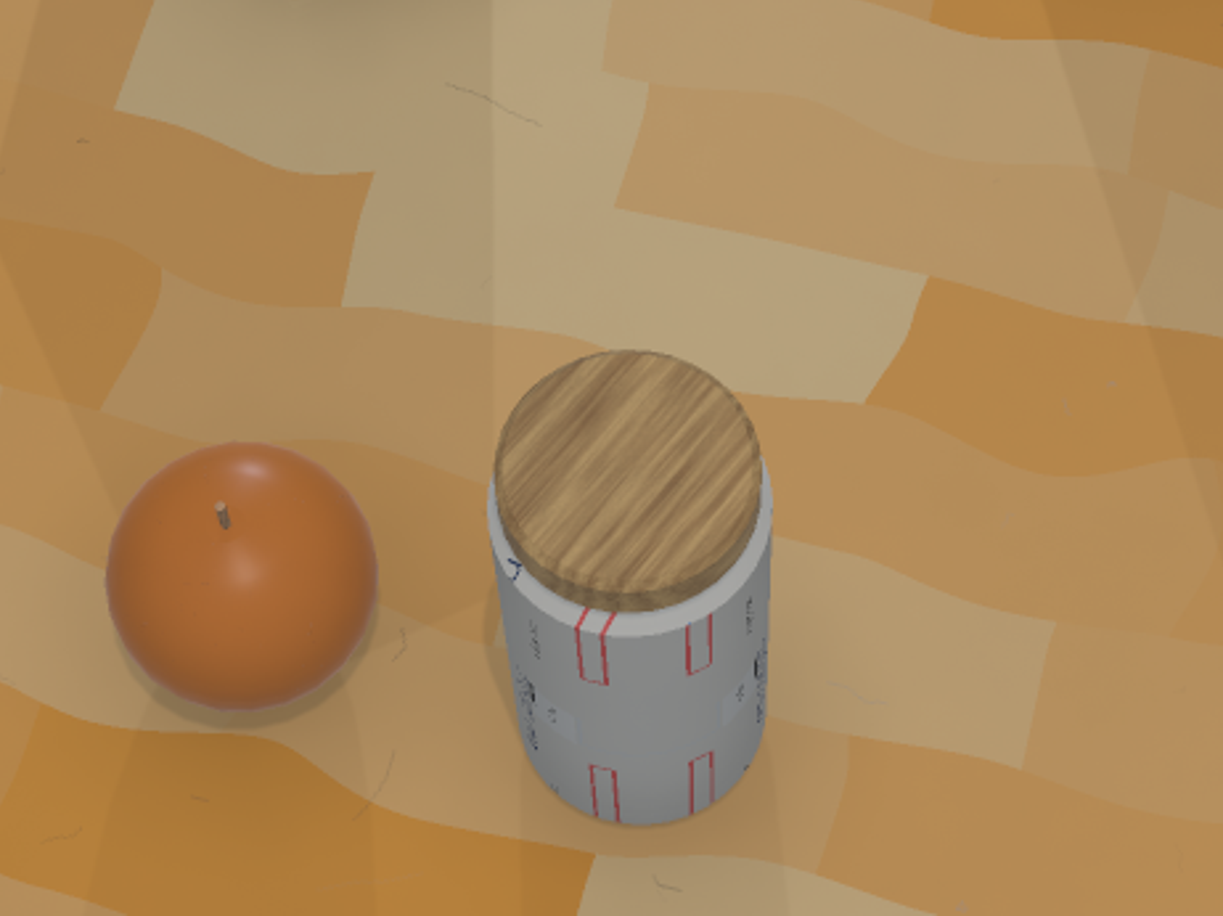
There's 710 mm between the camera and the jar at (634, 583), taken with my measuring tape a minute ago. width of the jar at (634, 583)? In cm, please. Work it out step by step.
Depth = 71.0 cm (from the question)
Edge pixels: (498, 587), (769, 587)
Span in the image = 769 - 498 = 271 px
Focal length: about 3240 px
Actual span = depth * span in the image / focal length = 71.0 * 271 / 3240 = 5.9 cm
